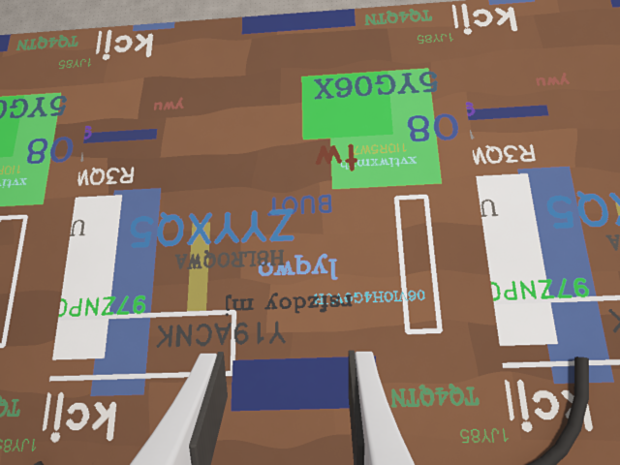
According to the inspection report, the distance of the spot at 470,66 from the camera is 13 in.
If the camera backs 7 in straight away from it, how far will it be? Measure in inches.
20 in
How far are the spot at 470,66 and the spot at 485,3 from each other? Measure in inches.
about 1.9 in
